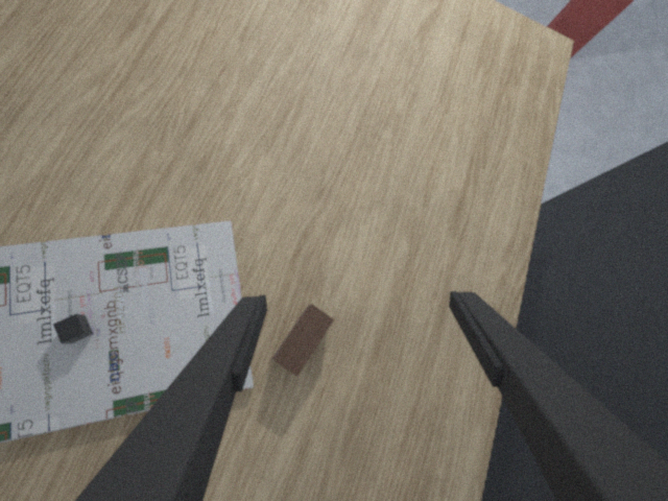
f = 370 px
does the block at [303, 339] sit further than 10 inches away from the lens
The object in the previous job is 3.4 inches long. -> Yep
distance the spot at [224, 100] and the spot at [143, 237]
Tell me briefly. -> Straight-line distance, the spot at [224, 100] to the spot at [143, 237]: 7.1 inches.
